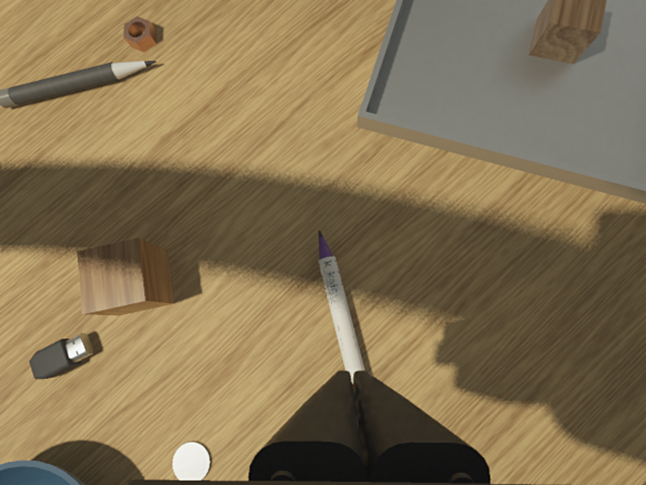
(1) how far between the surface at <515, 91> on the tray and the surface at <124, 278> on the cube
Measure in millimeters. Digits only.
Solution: 266
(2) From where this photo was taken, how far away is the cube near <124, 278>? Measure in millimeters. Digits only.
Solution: 218
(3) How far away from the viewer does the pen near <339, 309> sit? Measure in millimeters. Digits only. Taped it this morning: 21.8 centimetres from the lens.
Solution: 218
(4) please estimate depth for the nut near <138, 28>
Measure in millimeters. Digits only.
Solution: 272
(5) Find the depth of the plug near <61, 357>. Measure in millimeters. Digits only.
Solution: 222
